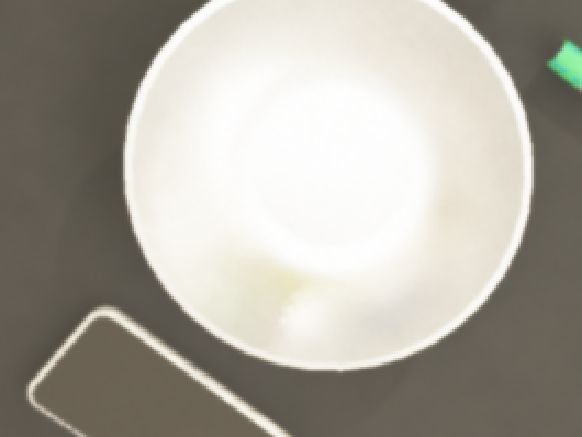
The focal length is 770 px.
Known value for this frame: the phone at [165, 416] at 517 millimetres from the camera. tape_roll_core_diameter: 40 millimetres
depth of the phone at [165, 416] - 517 millimetres.
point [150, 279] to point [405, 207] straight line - 168 millimetres.
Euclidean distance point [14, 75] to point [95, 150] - 58 millimetres.
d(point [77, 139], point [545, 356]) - 330 millimetres.
